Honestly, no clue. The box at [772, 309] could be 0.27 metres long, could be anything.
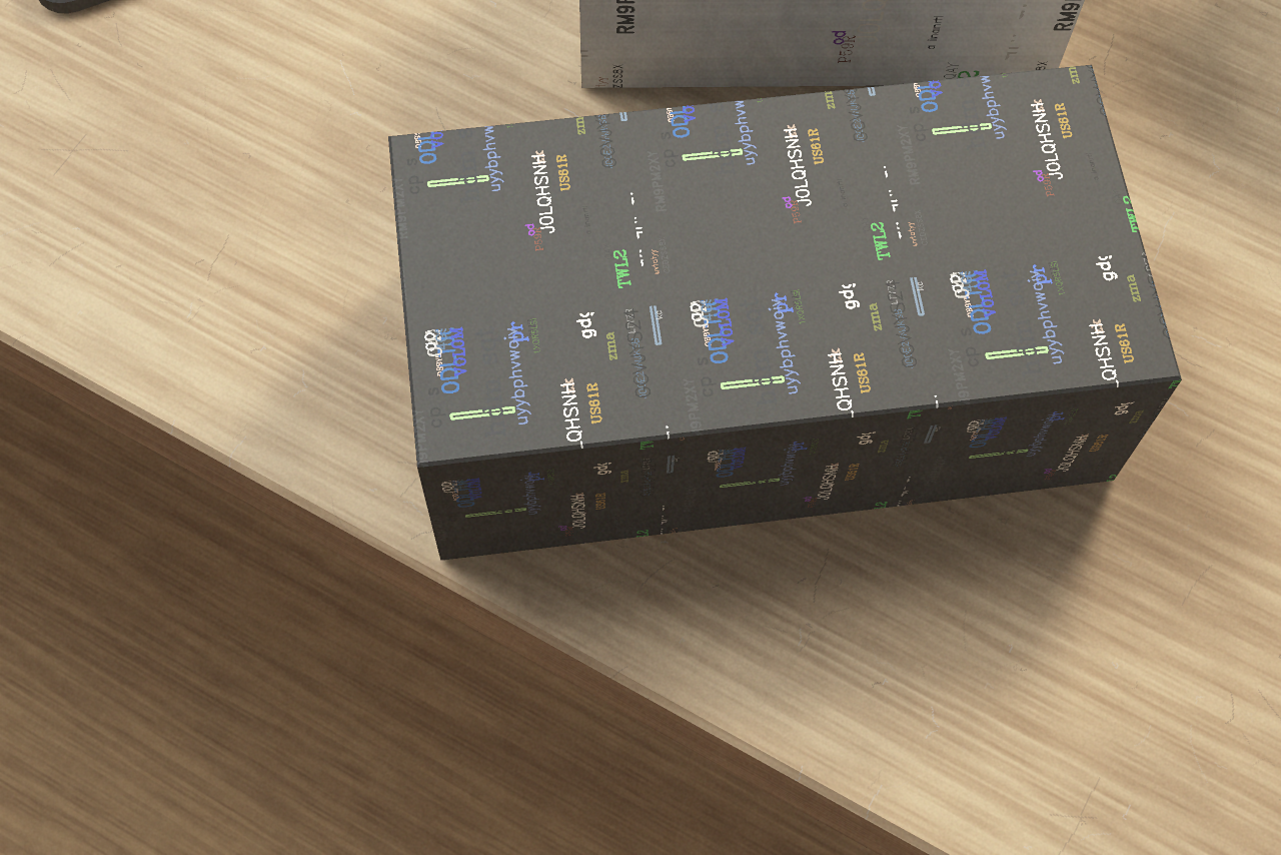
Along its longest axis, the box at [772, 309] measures 0.182 metres.
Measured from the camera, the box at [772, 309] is 0.428 metres away.
